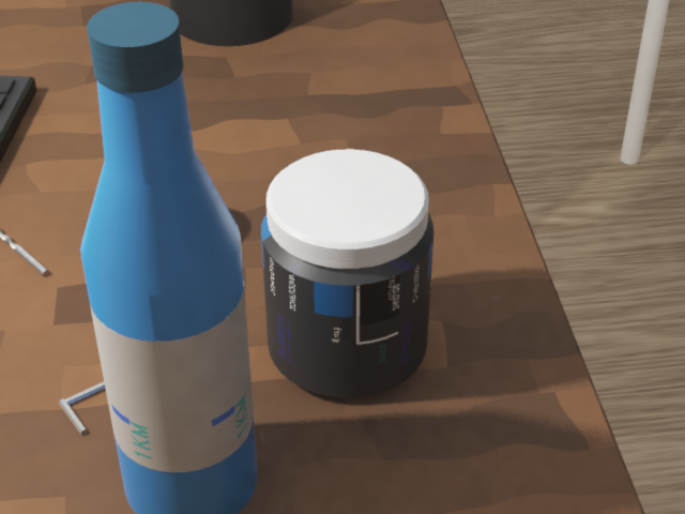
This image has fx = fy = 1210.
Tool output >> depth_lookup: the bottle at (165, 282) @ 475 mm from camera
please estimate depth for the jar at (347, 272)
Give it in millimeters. 581 mm.
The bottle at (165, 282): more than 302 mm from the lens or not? Yes.
